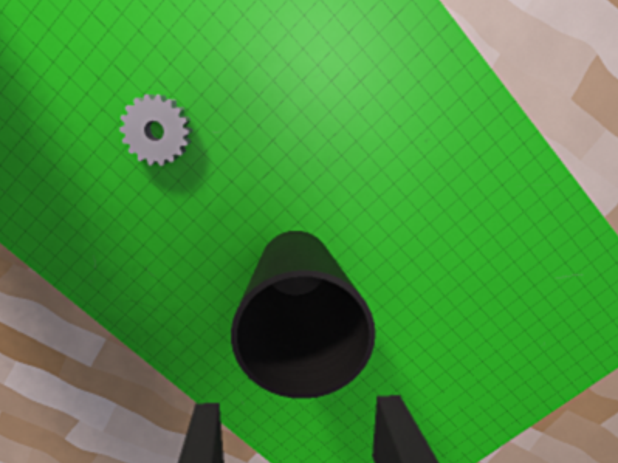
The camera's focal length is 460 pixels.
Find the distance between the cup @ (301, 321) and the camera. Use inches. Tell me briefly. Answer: The cup @ (301, 321) is at a depth of 11.4 in.
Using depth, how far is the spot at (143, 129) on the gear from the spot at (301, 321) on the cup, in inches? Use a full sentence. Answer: The distance from the spot at (143, 129) on the gear to the spot at (301, 321) on the cup is 6 in.
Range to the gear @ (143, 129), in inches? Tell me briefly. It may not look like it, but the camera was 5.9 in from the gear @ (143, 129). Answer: The gear @ (143, 129) is at a depth of 5.9 in.
